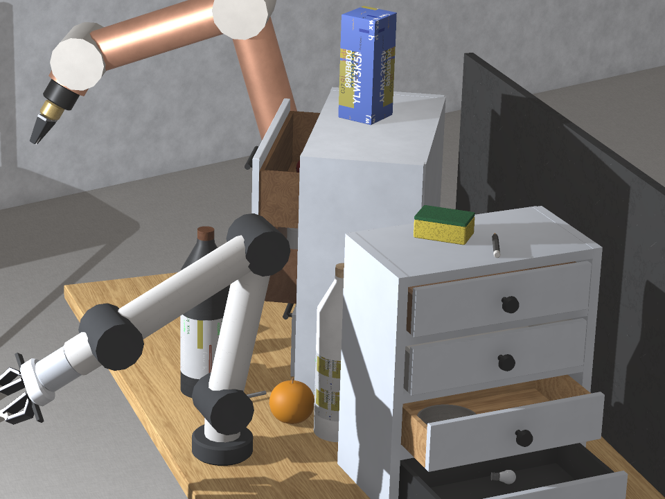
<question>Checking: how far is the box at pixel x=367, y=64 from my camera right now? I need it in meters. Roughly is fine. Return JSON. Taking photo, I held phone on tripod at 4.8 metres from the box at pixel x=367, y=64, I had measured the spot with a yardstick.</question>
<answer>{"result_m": 4.8}</answer>
